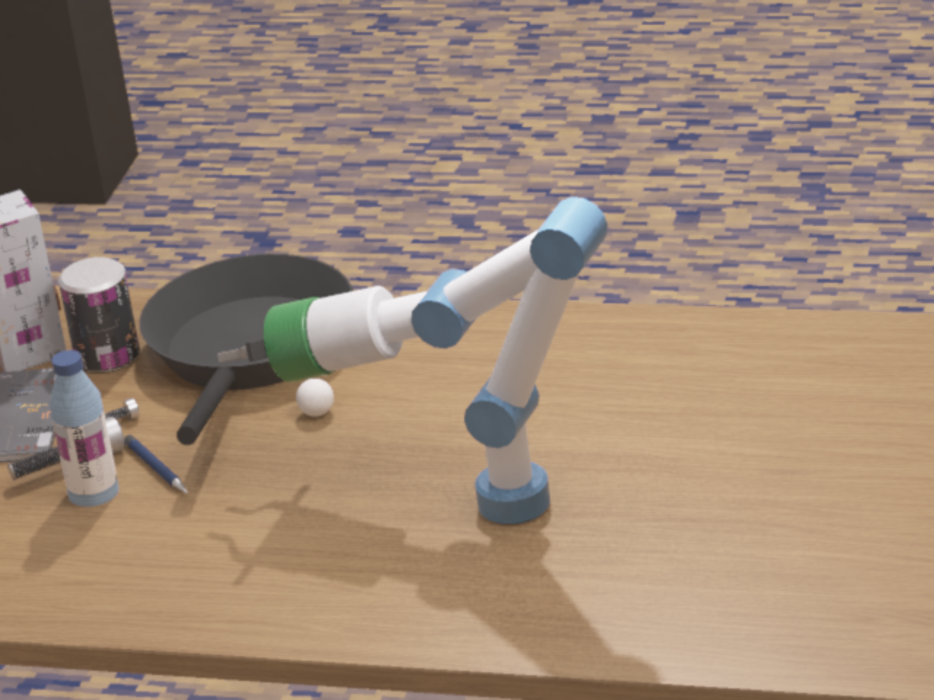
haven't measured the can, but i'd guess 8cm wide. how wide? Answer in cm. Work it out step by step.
Distance ≈ 386.7 cm
Opposite edges: (67, 321), (132, 308)
Apparent size = sqrt((132 - 67)^2 + (321 - 308)^2) = 66 px
Focal length ≈ 3520 px
True size = distance * apparent size / focal length = 386.7 * 66 / 3520 = 7.3 cm
